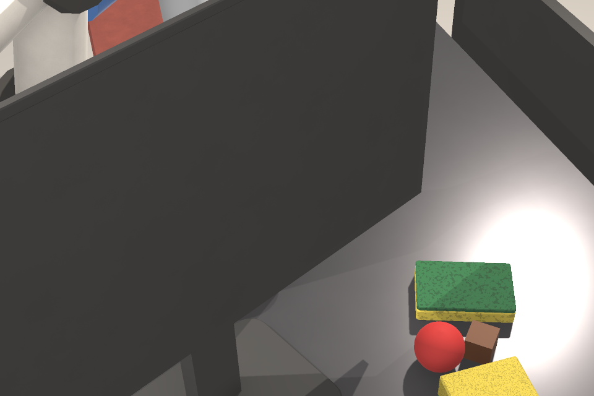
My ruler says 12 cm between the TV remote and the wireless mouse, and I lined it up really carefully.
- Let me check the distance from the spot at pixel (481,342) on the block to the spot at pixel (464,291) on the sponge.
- 8.1 cm
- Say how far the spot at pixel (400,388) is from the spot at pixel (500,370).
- 11.3 cm
